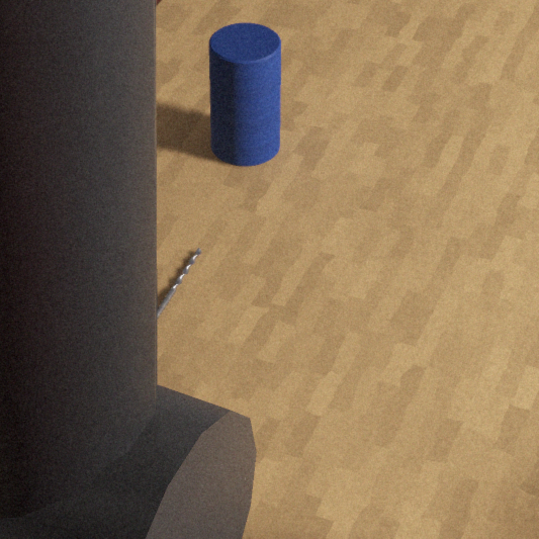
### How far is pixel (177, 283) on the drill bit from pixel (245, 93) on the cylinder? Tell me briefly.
About 10.7 cm, straight-line.

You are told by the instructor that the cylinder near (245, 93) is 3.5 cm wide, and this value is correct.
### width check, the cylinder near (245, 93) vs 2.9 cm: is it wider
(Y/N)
Y.

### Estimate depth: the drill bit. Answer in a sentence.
The depth is 74.5 cm.

